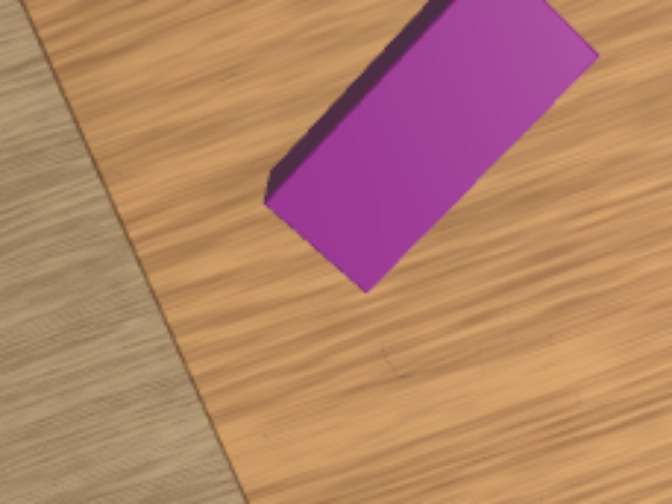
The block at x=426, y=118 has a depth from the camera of 357 mm.
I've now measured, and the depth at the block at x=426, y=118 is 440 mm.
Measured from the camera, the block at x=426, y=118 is 440 mm away.
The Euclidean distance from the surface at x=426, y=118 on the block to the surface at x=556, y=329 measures 131 mm.
